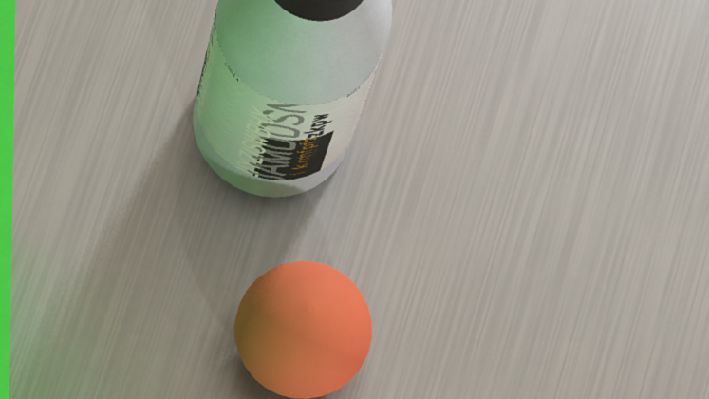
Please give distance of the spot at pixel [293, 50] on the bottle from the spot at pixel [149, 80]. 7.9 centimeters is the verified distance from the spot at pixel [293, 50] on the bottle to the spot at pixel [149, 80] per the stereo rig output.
It comes to 7.9 centimeters.

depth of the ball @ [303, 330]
That's 67.1 centimeters.

